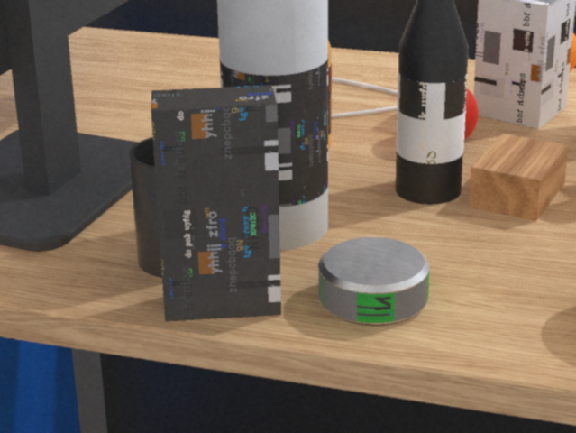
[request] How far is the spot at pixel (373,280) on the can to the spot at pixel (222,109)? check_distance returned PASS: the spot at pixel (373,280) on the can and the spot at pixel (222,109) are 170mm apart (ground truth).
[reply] 170mm, as you mentioned.
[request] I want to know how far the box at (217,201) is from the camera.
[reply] 915mm.
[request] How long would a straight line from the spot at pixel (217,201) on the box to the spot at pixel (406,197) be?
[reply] Straight line: 267mm.
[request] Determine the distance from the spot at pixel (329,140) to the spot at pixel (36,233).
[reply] It comes to 312mm.
